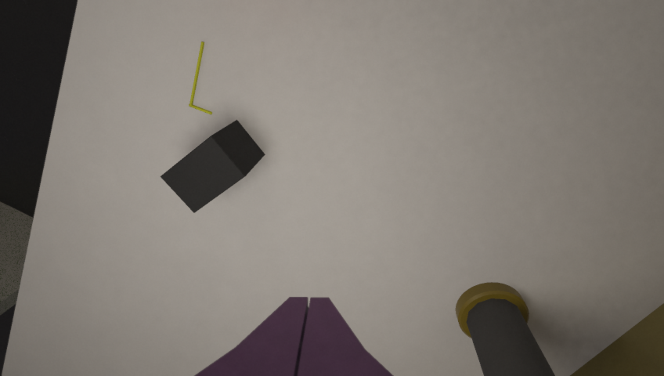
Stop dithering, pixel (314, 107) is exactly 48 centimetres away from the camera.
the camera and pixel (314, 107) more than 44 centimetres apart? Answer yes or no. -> yes
